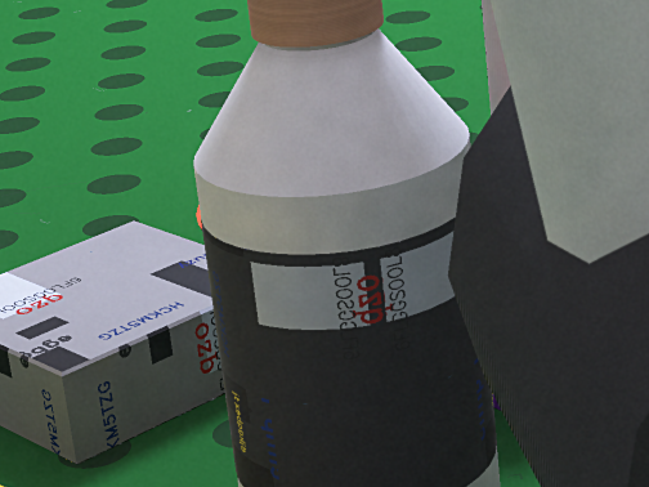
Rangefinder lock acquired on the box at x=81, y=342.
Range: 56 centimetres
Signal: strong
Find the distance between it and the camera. 56 centimetres
